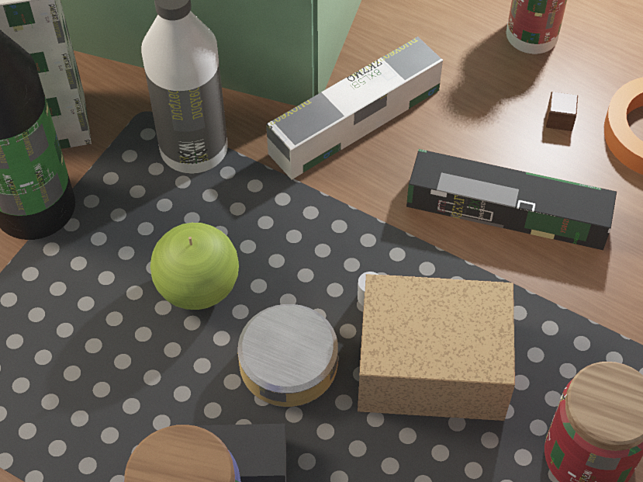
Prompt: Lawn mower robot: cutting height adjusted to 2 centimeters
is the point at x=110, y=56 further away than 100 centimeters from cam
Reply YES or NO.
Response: YES

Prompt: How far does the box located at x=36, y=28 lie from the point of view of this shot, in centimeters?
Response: 105

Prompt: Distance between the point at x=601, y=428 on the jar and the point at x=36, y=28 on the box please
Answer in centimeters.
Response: 57

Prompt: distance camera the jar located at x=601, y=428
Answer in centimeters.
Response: 91

